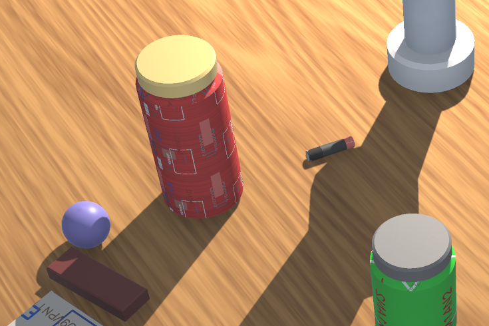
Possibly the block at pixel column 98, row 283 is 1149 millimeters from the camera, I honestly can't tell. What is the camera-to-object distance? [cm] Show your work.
Real span ~ 3.2 cm
Opposite edges: (88, 300), (107, 267)
Span in the image = sqrt((107 - 88)**2 + (300 - 267)**2) = 38 px
Focal length ~ 1310 px
Depth = focal length * real span / span in the image = 1310 * 3.2 / 38 = 110.3 cm
